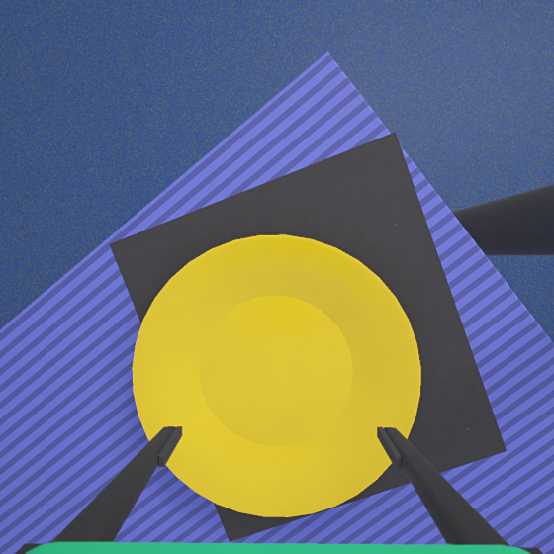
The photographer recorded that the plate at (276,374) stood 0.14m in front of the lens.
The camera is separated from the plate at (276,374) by 0.14m.
